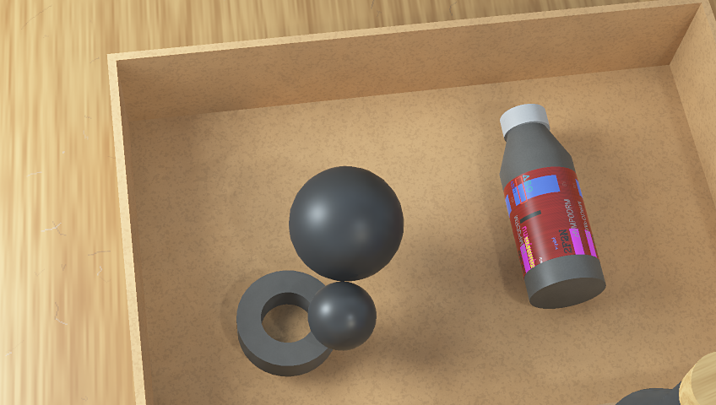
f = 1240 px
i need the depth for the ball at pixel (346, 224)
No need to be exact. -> 68 centimeters.
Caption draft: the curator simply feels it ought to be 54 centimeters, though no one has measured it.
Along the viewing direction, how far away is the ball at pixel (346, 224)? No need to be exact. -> 68 centimeters.
